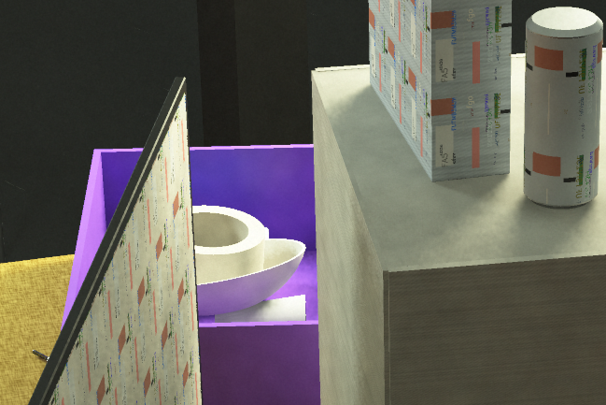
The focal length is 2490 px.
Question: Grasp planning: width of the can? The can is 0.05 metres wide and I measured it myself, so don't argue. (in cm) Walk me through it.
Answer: Real size ≈ 5.0 cm (given)
Answer: 5.0 cm
